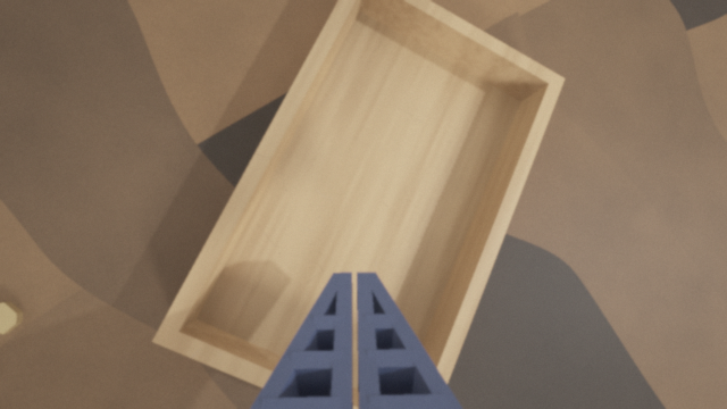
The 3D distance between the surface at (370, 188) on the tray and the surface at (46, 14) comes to 11.3 centimetres.
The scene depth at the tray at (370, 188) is 11.8 centimetres.
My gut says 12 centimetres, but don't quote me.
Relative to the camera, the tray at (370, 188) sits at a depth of 11.8 centimetres.
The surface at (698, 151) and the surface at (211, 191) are 19 centimetres apart.
